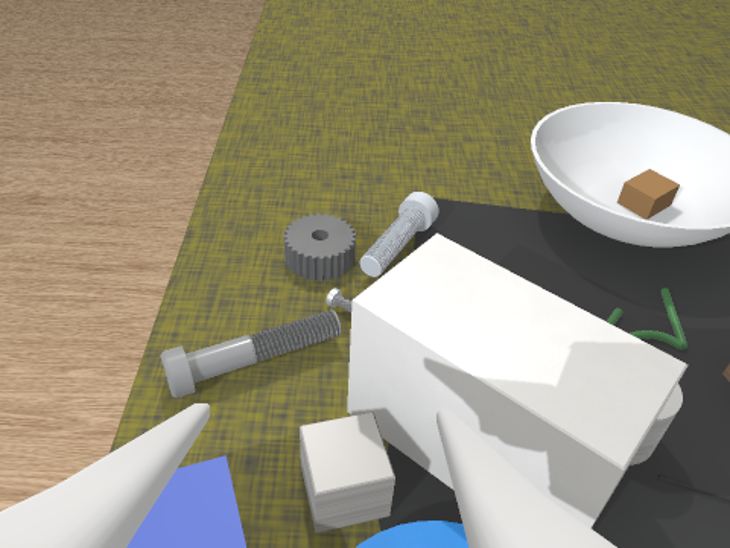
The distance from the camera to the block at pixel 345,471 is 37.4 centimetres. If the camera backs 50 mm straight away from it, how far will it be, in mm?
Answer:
424 mm
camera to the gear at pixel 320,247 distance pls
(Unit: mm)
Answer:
556 mm
